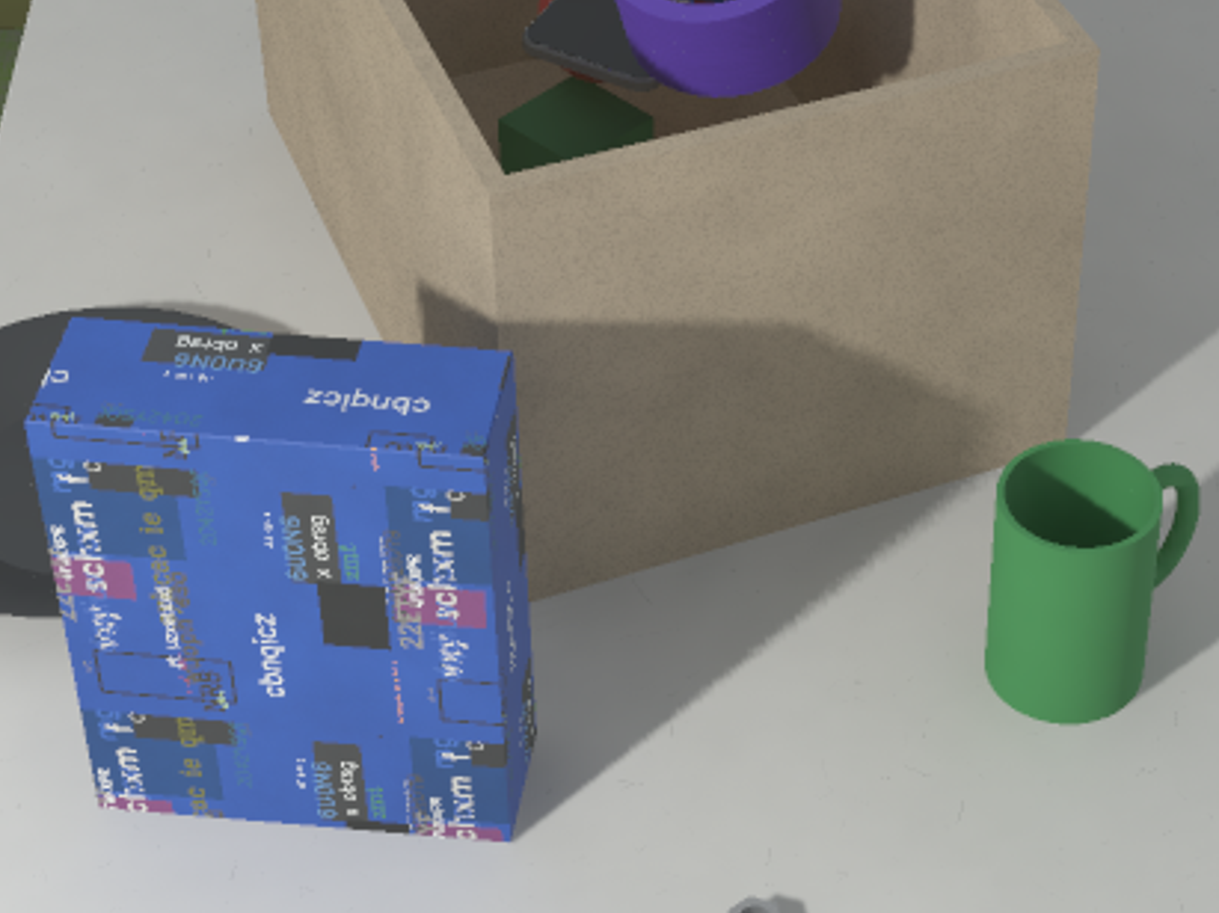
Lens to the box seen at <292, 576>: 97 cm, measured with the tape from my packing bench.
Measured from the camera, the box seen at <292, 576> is 97 cm away.
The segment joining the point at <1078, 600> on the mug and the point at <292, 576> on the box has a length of 26 cm.
